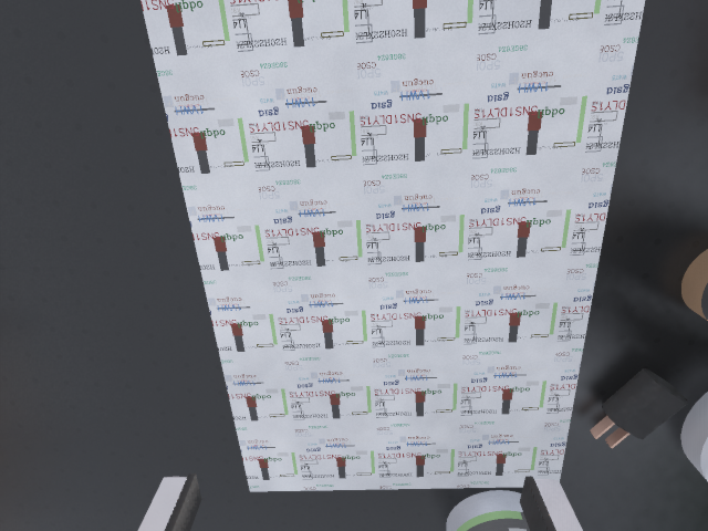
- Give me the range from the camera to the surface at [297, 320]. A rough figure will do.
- 24 cm
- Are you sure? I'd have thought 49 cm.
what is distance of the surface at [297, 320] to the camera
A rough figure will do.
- 24 cm
